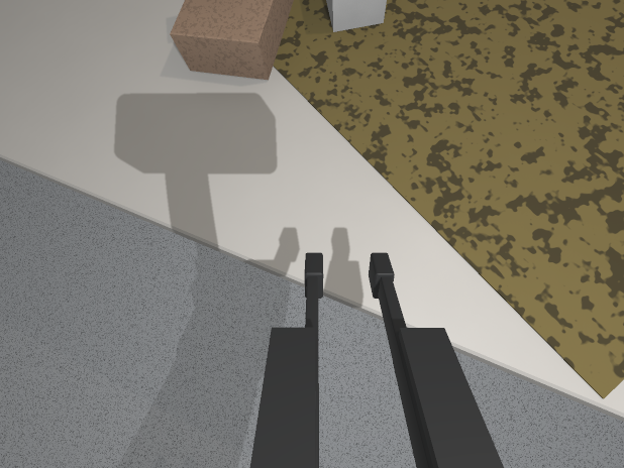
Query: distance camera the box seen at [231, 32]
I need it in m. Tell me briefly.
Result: Maybe 0.244 meters.
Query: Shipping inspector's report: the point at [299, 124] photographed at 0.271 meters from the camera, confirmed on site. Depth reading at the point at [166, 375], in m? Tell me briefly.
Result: Depth: 0.899 meters.
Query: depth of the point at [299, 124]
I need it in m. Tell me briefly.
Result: Depth: 0.271 meters.
